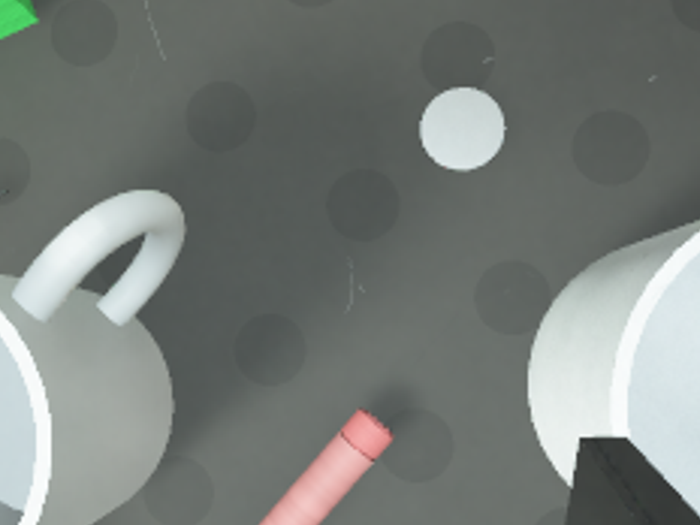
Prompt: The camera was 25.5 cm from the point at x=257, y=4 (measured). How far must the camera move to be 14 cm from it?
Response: 11.5 cm.

